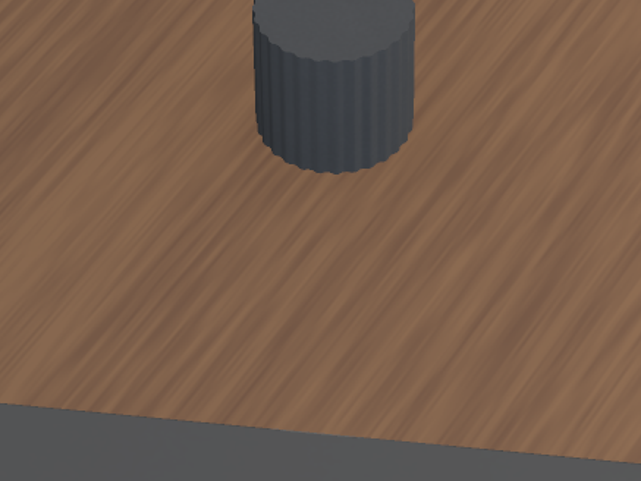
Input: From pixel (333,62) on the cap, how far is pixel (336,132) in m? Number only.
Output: 0.016
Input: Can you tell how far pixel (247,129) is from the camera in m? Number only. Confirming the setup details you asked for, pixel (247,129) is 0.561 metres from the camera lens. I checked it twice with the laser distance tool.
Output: 0.561
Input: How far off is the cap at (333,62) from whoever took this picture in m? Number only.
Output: 0.535
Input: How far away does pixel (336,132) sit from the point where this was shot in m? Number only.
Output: 0.547
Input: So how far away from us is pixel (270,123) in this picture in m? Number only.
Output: 0.553
